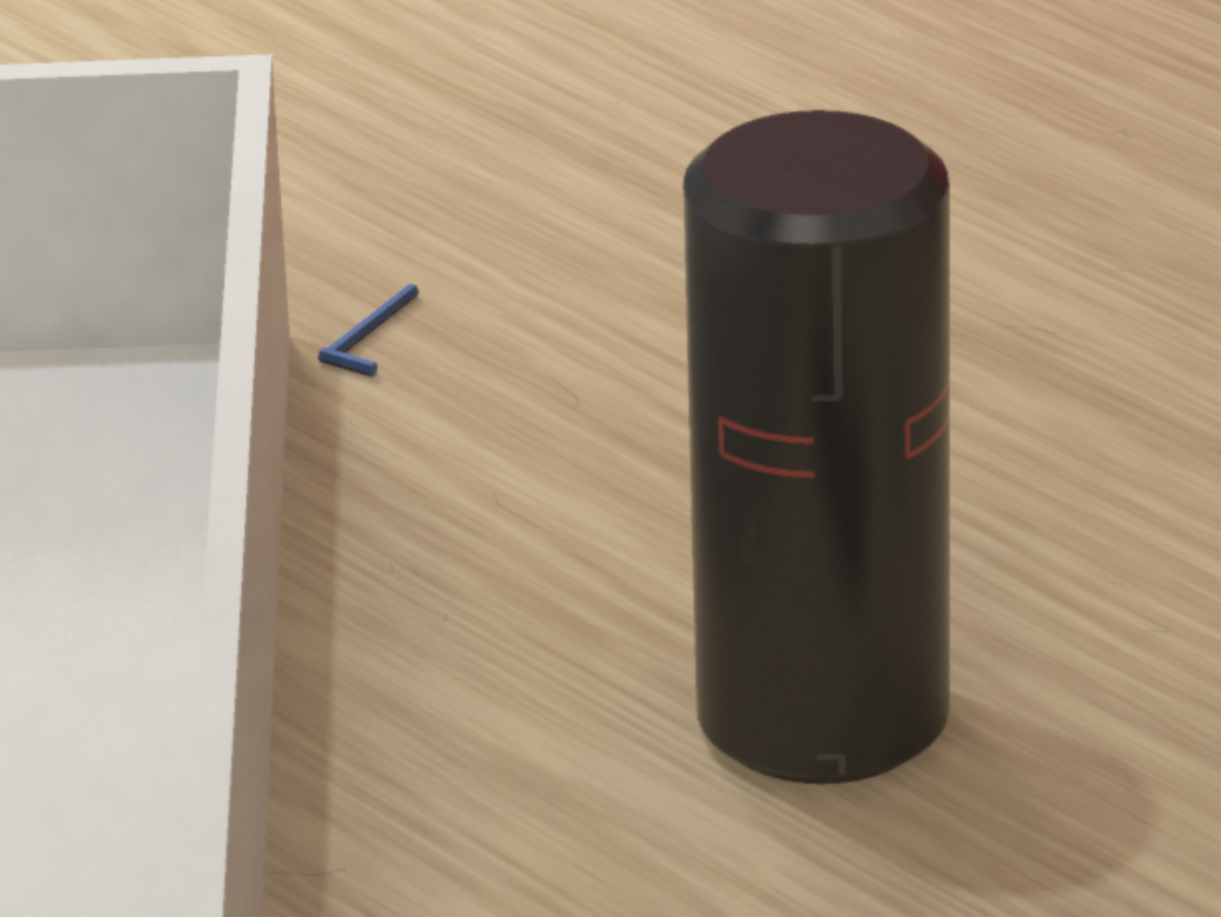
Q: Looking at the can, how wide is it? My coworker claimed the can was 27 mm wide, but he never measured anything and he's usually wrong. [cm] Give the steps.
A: Distance from the camera ≈ 117.6 cm
Edges: (691, 446), (949, 446)
Apparent span = 949 - 691 = 258 px
Focal length ≈ 5800 px
Physical span = distance from the camera * apparent span / focal length = 117.6 * 258 / 5800 = 5.2 cm
